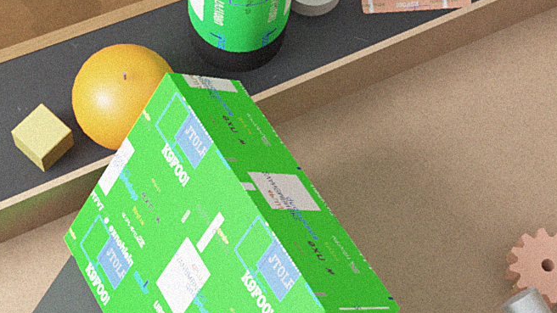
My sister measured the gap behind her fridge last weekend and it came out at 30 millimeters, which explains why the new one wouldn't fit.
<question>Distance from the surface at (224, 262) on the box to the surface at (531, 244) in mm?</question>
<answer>274</answer>
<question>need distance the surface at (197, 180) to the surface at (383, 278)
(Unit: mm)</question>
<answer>213</answer>
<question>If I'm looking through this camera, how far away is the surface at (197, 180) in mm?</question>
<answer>885</answer>
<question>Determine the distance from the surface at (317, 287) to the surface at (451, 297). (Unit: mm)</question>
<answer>248</answer>
